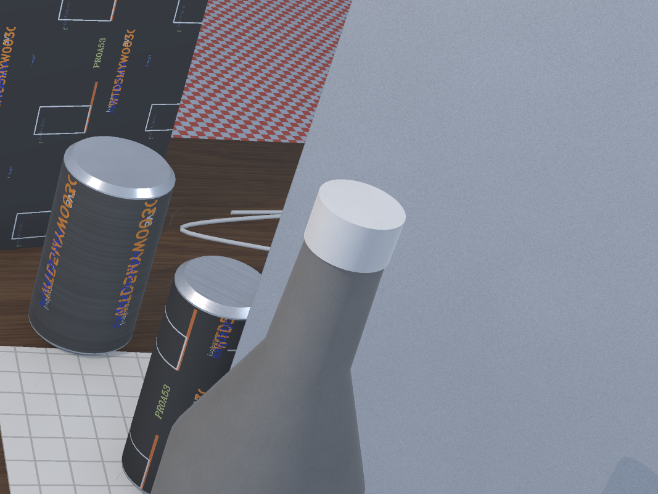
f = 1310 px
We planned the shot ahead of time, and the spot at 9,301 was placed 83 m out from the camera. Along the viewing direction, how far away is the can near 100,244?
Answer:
around 76 cm
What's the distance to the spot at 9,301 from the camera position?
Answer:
About 83.3 cm, going by the photo. Is 83 m a typo?
